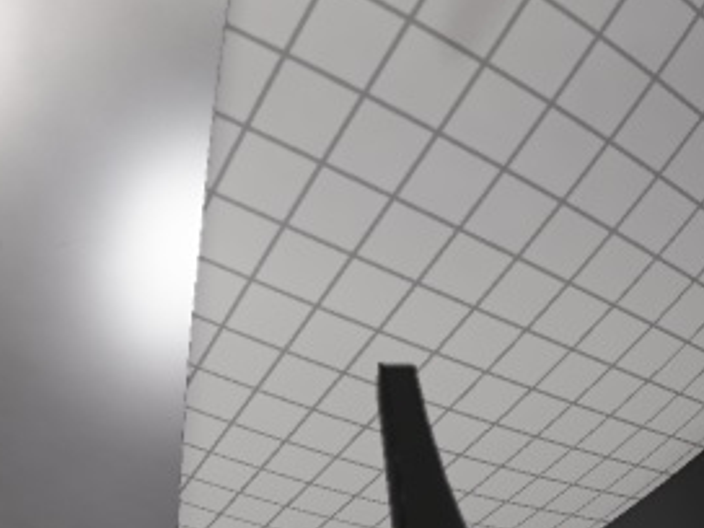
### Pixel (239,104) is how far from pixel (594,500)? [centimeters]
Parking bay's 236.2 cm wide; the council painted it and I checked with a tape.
Roughly 20.3 centimetres.

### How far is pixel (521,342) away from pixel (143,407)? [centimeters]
Roughly 11 centimetres.

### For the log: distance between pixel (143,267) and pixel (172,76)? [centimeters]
Roughly 5 centimetres.

